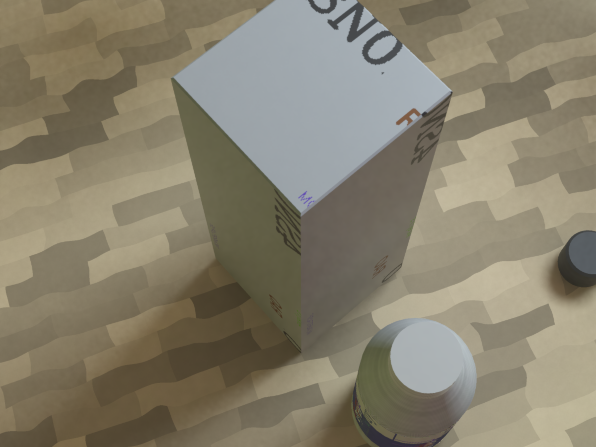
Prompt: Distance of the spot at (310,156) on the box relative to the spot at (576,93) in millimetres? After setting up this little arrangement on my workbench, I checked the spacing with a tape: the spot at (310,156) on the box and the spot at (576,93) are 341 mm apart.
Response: 341 mm.

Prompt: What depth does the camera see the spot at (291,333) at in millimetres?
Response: Approximately 612 mm.

